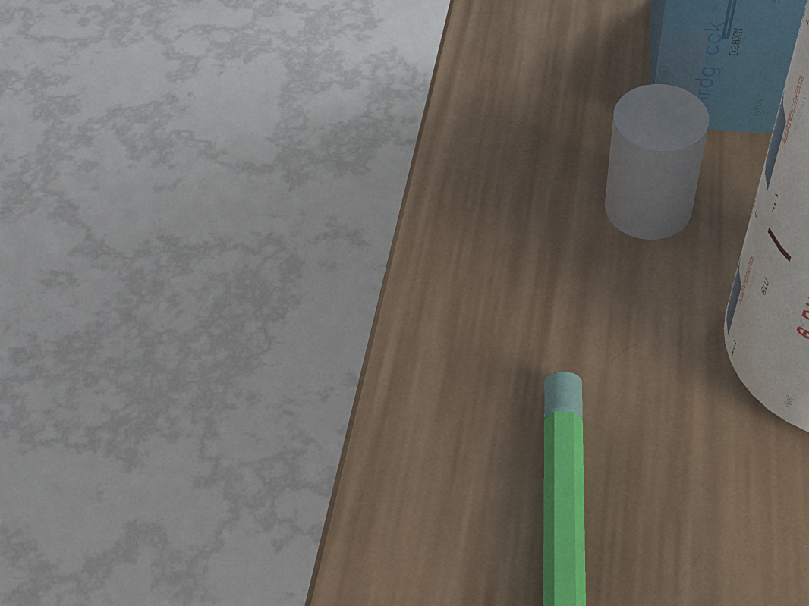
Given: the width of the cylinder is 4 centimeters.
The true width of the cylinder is 4 centimeters.
